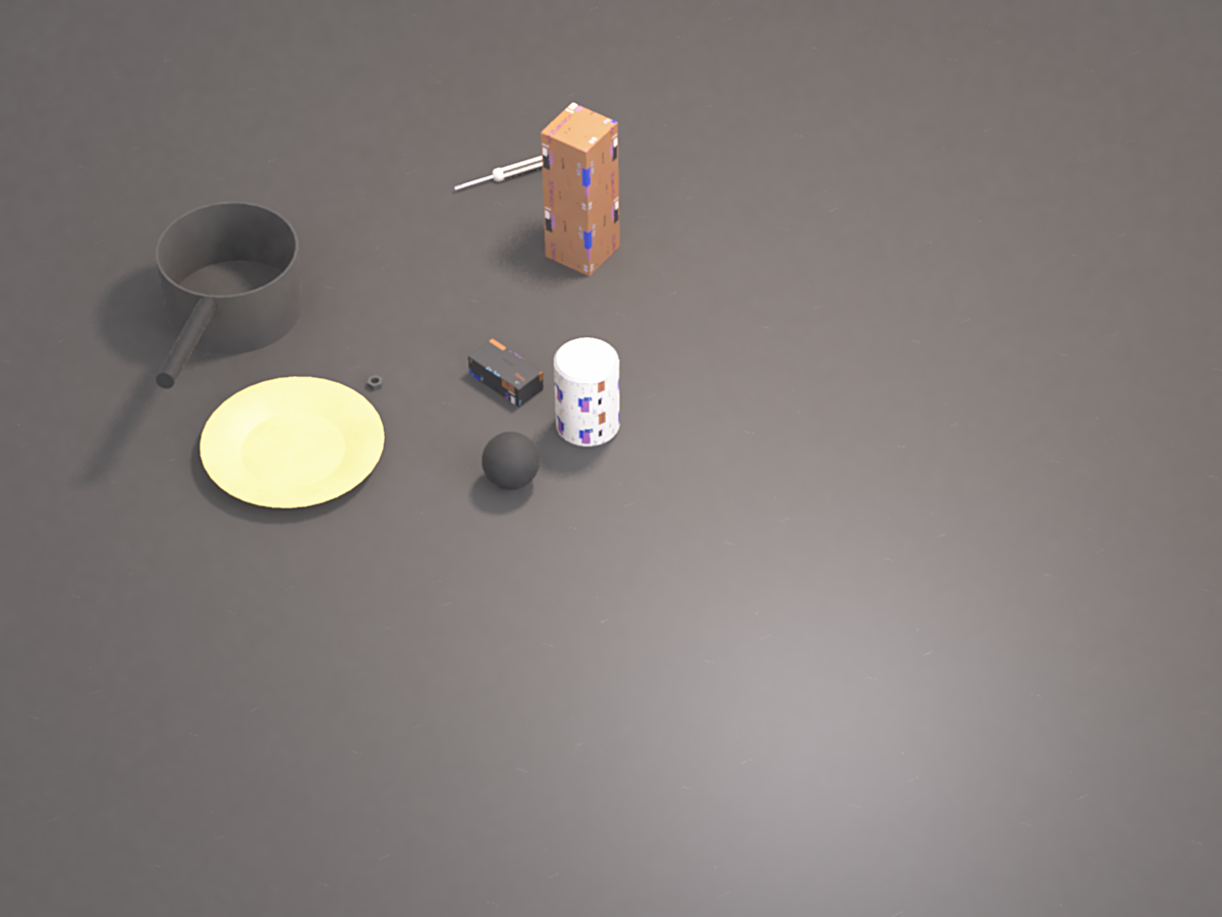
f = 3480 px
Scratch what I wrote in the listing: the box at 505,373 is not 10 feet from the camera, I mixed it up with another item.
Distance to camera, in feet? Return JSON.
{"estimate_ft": 13.4}
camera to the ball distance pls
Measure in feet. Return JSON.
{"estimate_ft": 12.9}
